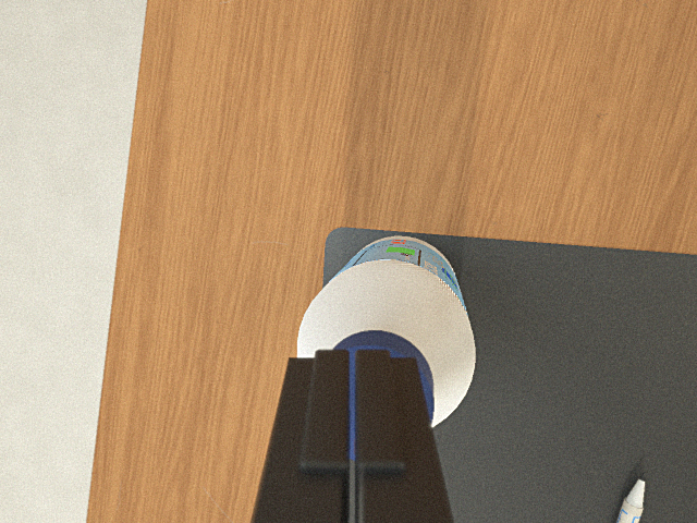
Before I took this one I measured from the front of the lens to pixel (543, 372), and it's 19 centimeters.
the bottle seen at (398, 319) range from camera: 11 centimeters
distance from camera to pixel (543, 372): 19 centimeters
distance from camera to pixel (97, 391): 88 centimeters
